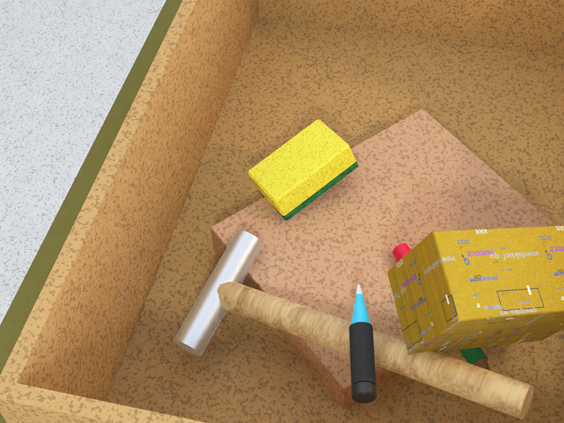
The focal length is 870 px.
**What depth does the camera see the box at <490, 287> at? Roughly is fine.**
I'd say 60cm.

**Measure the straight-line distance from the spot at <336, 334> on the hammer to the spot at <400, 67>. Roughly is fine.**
Roughly 40cm in a straight line.

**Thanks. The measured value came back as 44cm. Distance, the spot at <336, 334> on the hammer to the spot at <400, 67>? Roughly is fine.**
It comes to 44cm.

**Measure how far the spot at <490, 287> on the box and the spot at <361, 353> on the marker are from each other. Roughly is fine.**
It comes to 12cm.

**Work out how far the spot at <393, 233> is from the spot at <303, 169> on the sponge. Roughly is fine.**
It comes to 11cm.

